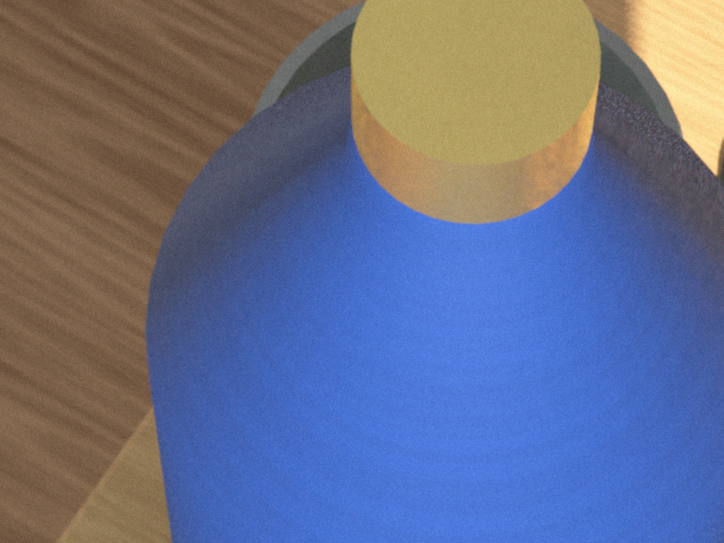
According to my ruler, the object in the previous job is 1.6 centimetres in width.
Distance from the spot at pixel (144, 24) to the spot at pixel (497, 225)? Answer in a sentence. It's about 109.3 centimetres.
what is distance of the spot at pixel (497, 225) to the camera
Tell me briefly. Maybe 42.3 centimetres.
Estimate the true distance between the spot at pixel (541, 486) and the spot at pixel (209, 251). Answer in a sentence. It's about 5.7 centimetres.
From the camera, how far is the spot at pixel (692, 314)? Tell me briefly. 46.1 centimetres or so.
